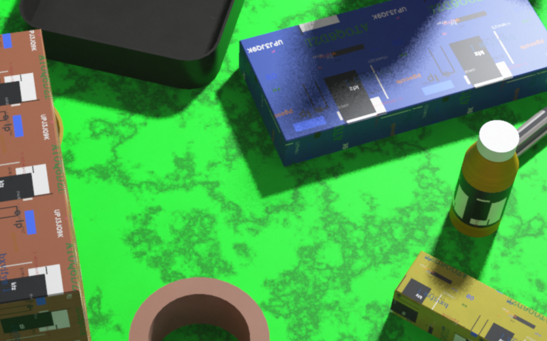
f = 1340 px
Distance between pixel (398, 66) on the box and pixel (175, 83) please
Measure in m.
Approximately 0.196 metres.
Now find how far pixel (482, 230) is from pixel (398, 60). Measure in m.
I get 0.17 metres.
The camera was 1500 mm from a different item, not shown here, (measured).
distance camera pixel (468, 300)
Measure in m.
Maybe 1.032 metres.
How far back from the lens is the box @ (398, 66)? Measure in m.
Looks like 1.157 metres.
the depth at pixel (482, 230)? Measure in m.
It's roughly 1.097 metres from the lens.
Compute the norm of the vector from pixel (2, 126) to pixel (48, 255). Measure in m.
Around 0.099 metres, point to point.
